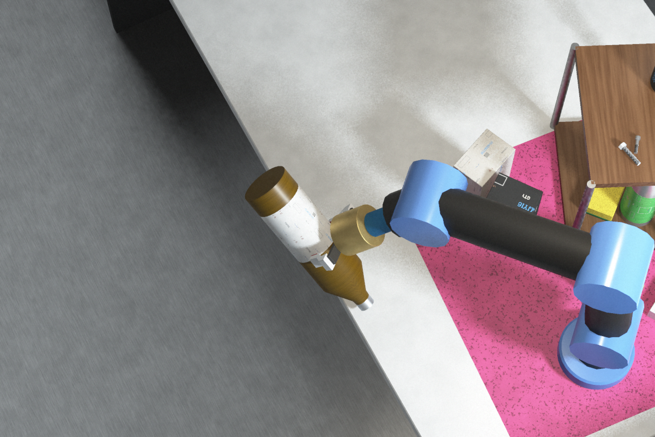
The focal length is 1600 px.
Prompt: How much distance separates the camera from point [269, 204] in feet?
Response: About 9.1 feet.

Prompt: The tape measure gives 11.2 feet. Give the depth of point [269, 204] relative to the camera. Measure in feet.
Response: It's 11.2 feet away.

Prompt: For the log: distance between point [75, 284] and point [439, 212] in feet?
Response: Straight line: 6.1 feet.

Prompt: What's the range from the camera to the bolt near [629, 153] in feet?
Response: It's 10.9 feet away.

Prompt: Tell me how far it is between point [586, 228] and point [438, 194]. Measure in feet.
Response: It comes to 1.8 feet.

